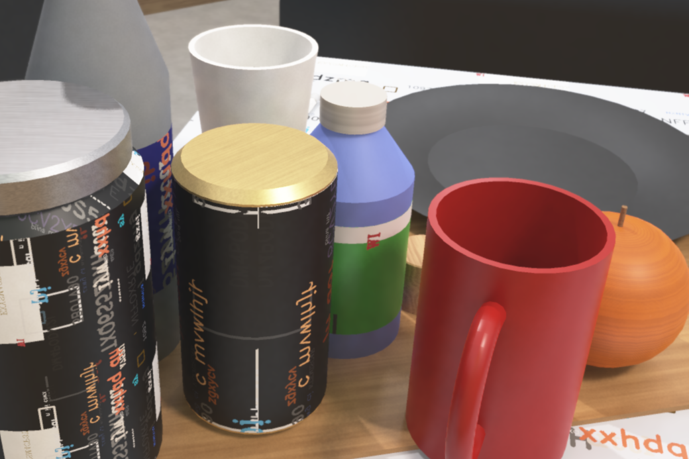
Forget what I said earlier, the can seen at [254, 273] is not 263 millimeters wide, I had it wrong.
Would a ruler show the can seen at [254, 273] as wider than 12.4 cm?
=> No
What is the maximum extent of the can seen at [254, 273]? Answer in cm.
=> Roughly 13.2 cm
